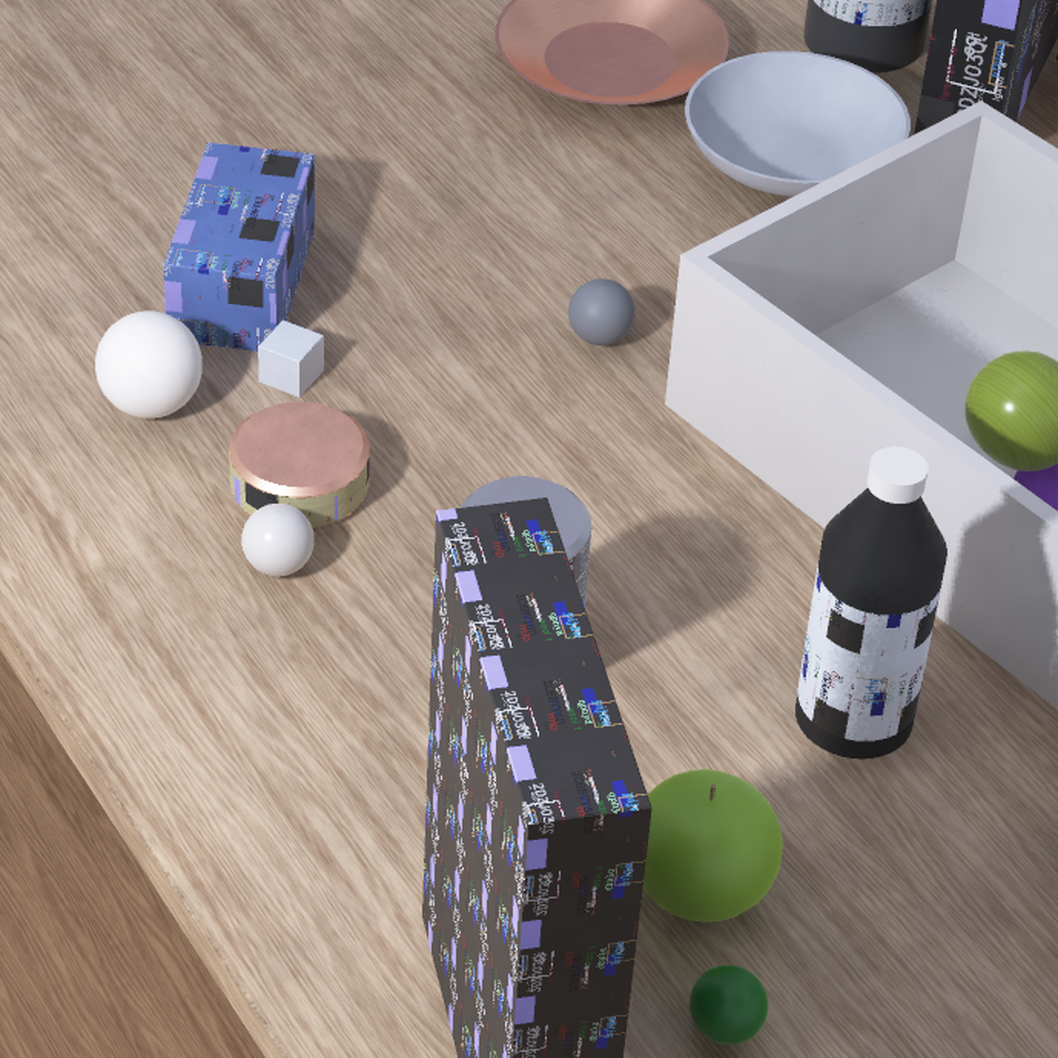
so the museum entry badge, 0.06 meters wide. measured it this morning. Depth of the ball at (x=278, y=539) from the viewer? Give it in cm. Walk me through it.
True span ≈ 4.1 cm
Edge pixels: (243, 539), (314, 539)
Span in the image = 314 - 243 = 71 px
Focal length ≈ 2930 px
Distance from the camera = focal length * true span / span in the image = 2930 * 4.1 / 71 = 169.2 cm
